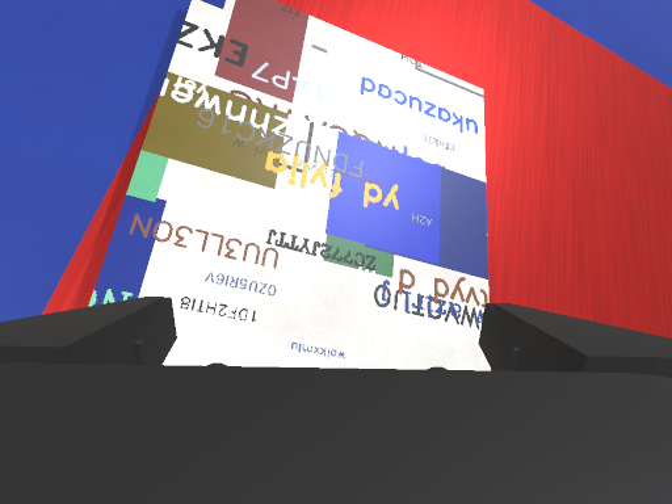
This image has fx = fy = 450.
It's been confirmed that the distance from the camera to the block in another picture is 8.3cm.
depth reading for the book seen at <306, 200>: 17.9cm.
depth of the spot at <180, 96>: 17.3cm.
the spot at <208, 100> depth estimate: 17.7cm.
